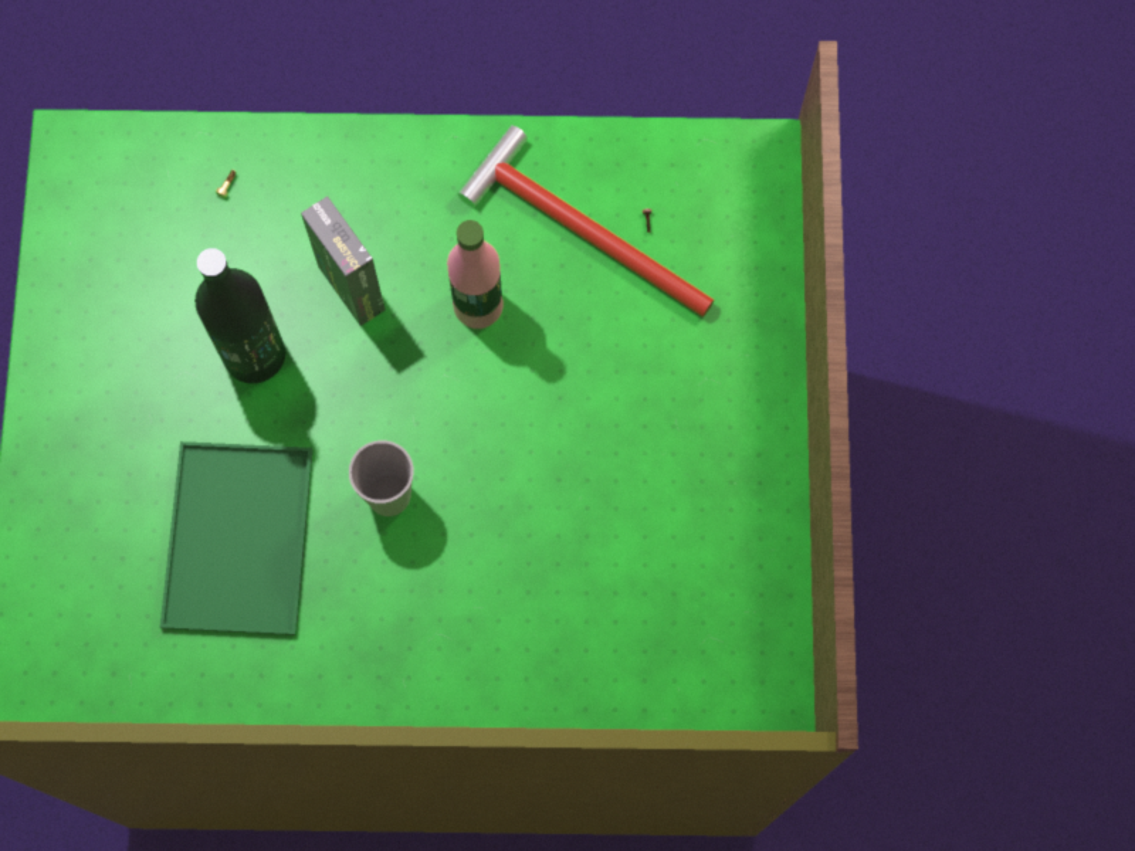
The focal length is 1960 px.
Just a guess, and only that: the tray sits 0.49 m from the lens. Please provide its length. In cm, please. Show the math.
Distance ≈ 227.7 cm
Edge pixels: (228, 631), (244, 445)
Size in pixels = √((244 − 228)² + (631 − 445)²) = 187 px
Real size = distance × size in pixels / focal length = 227.7 × 187 / 1960 = 21.7 cm
